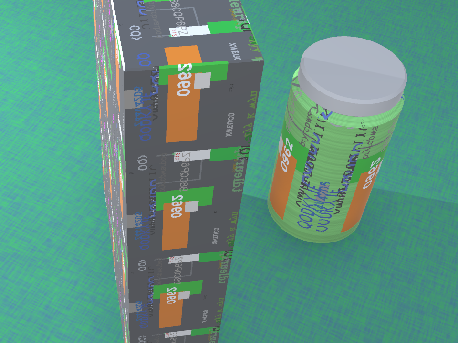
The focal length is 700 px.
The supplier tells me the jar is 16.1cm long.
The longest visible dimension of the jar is 16.1cm.
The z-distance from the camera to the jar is 46.7cm.
